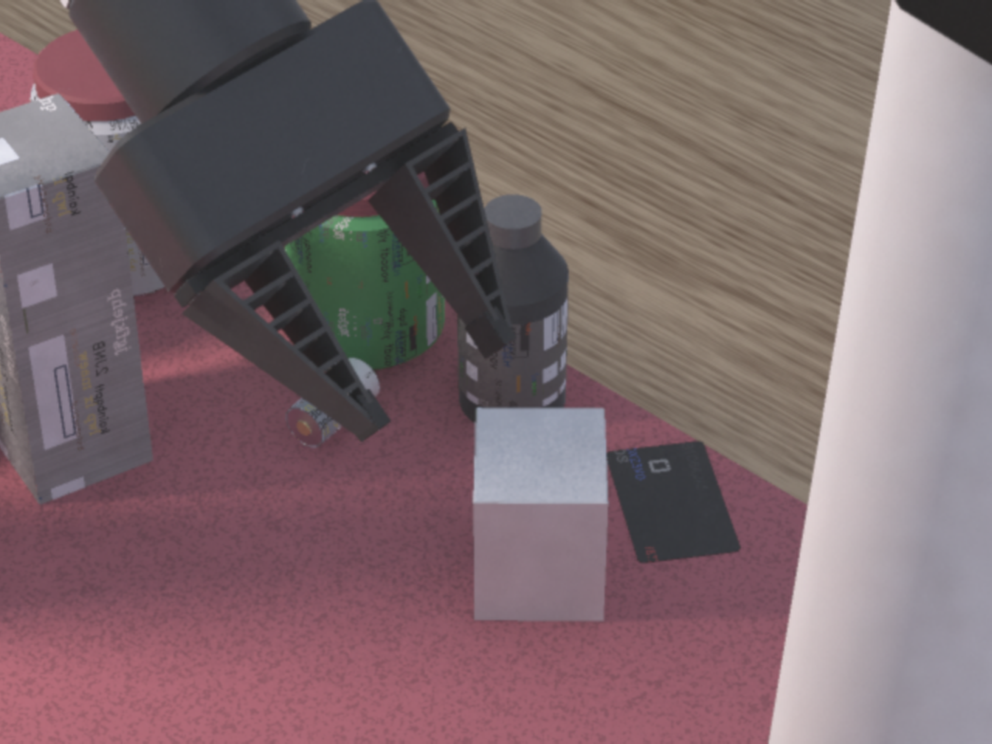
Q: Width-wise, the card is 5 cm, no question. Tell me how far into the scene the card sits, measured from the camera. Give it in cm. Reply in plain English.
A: The scene depth at the card is 121 cm.
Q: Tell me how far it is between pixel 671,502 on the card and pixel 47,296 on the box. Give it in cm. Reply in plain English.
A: The Euclidean distance from pixel 671,502 on the card to pixel 47,296 on the box measures 32 cm.
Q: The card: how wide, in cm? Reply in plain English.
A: The width of the card is 5 cm.
